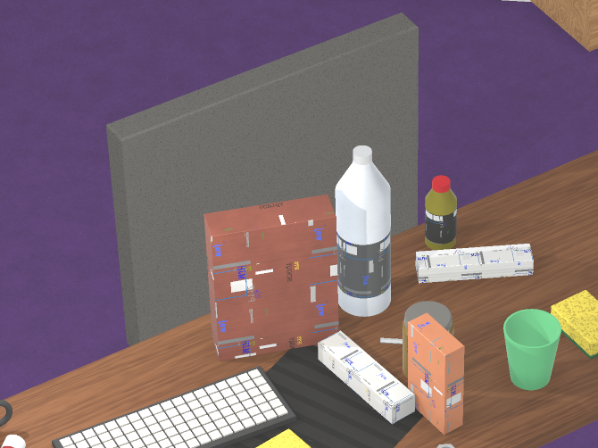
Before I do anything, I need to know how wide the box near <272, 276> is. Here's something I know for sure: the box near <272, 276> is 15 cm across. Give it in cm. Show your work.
Real span ≈ 15.0 cm, as given
No estimate is needed, so the answer is 15.0 cm.
